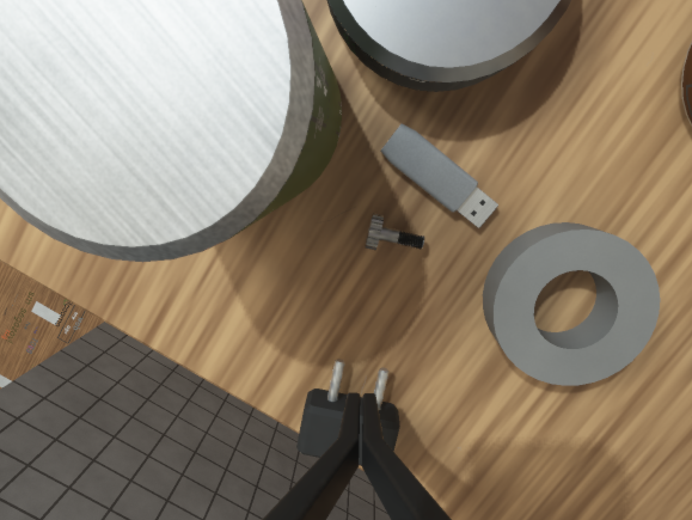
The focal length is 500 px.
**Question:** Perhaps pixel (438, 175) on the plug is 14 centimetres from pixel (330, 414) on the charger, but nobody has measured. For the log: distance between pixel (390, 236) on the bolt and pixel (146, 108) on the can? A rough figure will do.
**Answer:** As the crow flies, pixel (390, 236) on the bolt to pixel (146, 108) on the can is 12 centimetres.

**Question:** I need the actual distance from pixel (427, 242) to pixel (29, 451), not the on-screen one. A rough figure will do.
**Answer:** From pixel (427, 242) to pixel (29, 451) it is 52 centimetres.

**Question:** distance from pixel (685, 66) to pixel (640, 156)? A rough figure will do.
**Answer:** A straight line from pixel (685, 66) to pixel (640, 156) would be 3 centimetres long.

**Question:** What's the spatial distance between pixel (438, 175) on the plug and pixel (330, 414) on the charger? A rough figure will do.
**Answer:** Pixel (438, 175) on the plug and pixel (330, 414) on the charger are 11 centimetres apart.

